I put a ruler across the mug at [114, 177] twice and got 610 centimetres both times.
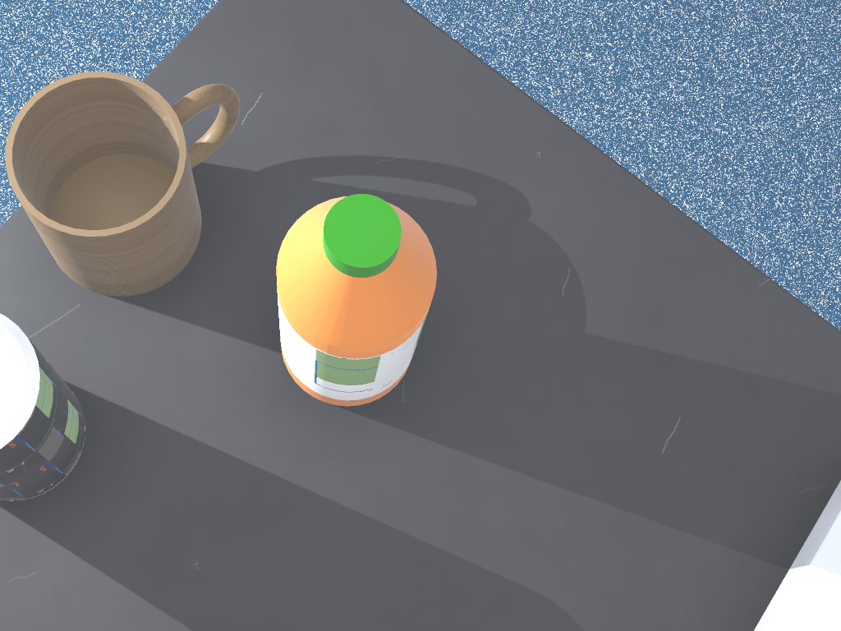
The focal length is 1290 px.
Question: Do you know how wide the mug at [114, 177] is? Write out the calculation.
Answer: 610 centimetres can't be right, so I'll go by the picture.
Distance from the camera ≈ 59.7 cm
Opposite edges: (7, 139), (198, 200)
Size in the image = √((198 − 7)² + (200 − 139)²) = 201 px
Real size = distance from the camera × size in the image / focal length = 59.7 × 201 / 1290 = 9.3 cm
